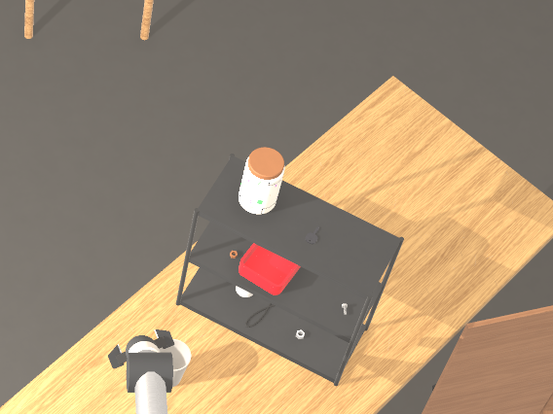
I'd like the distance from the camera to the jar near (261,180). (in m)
3.62
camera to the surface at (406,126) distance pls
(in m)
4.47
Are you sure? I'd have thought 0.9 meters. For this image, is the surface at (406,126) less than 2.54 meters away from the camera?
no
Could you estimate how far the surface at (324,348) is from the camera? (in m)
4.03
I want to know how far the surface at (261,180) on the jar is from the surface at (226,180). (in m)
0.17
